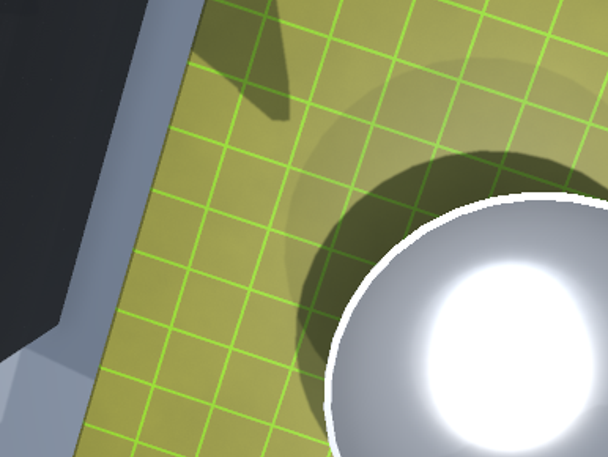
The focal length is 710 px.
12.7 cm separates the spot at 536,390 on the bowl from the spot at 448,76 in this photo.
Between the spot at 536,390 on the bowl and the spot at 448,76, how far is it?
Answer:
12.7 cm
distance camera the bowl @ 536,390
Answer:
~27.7 cm
